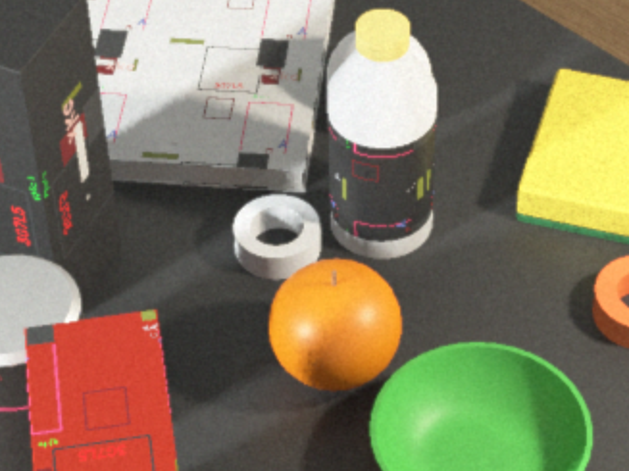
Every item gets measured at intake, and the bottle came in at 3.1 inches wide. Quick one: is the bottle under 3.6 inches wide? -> yes
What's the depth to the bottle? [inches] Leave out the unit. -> 55.2
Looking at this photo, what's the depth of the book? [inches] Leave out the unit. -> 64.3
